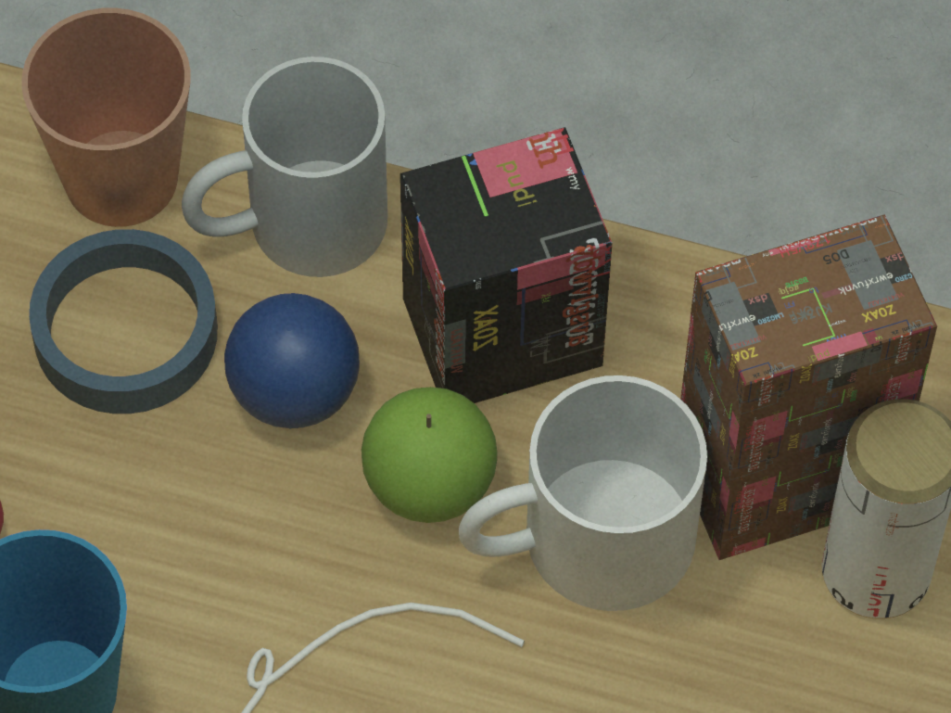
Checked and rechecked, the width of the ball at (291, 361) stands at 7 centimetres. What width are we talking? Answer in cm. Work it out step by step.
Real span = 7.0 cm (as stated)
Answer: 7.0 cm
